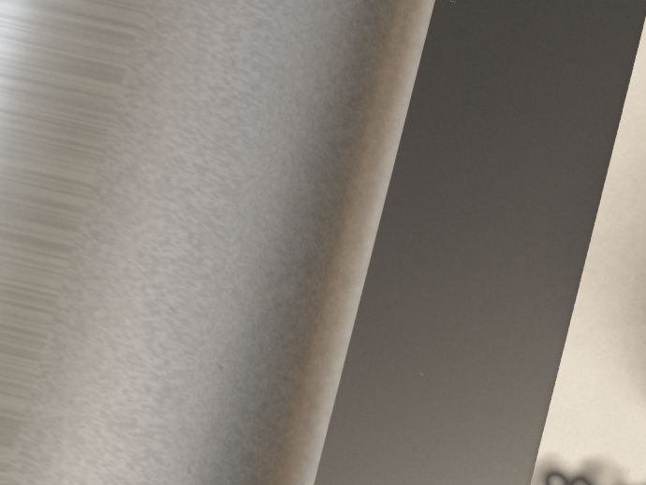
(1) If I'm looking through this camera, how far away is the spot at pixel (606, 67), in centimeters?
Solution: 81.5
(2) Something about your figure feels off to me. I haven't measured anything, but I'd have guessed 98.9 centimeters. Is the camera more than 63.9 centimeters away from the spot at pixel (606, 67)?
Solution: yes
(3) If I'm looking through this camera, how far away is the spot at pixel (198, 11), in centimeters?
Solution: 37.1
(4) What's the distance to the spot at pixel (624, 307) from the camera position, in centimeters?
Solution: 80.9
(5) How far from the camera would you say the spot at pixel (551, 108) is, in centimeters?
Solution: 81.5
